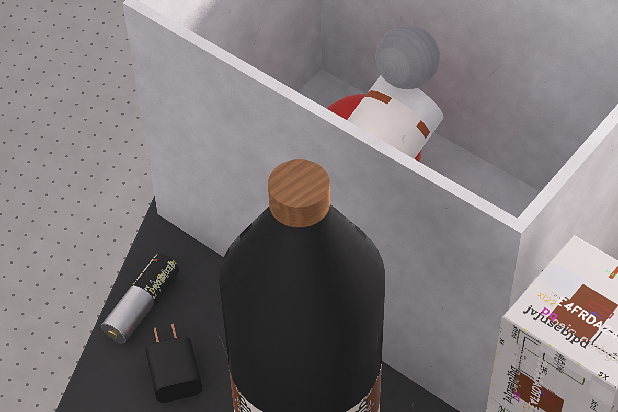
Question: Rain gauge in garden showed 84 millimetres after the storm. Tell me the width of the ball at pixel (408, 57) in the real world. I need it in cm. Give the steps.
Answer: Distance ≈ 92.2 cm
Edge pixels: (381, 74), (434, 39)
Size in the image = √((434 − 381)² + (74 − 39)²) = 64 px
Focal length ≈ 1400 px
Actual size = distance × size in the image ÷ focal length = 92.2 × 64 ÷ 1400 = 4.2 cm
